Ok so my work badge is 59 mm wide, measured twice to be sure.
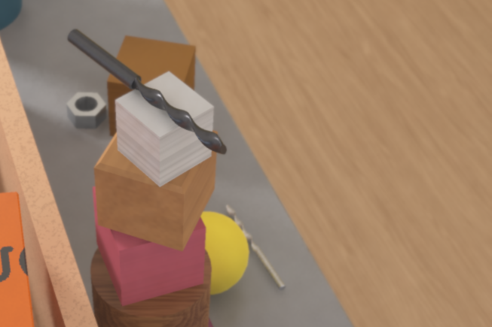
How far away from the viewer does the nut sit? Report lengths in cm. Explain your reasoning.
True span ≈ 2.1 cm
Edge pixels: (67, 110), (105, 110)
Apparent span = 105 − 67 = 38 px
Focal length ≈ 1000 px
Depth = focal length × true span / apparent span = 1000 × 2.1 / 38 = 55.3 cm
